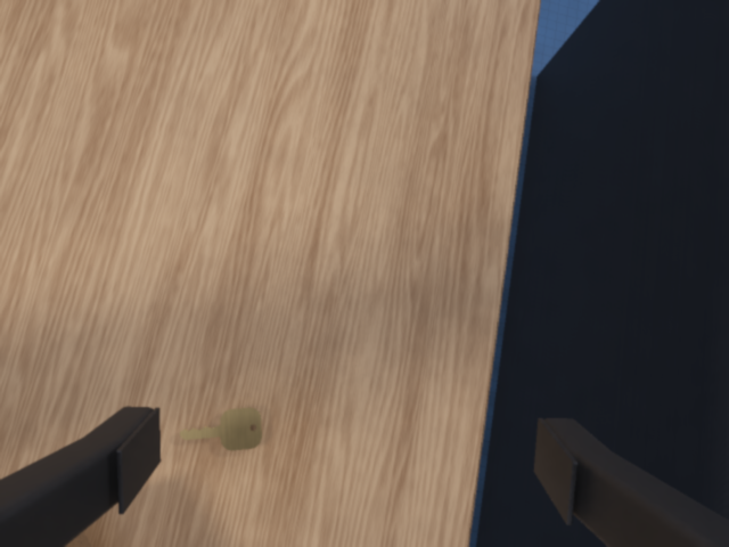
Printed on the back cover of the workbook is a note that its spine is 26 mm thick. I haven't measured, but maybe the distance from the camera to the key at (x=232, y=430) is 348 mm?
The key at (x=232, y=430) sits 355 mm from the camera.
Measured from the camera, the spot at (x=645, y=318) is 814 mm away.
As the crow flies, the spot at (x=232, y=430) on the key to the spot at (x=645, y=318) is 660 mm.
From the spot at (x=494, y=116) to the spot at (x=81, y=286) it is 309 mm.
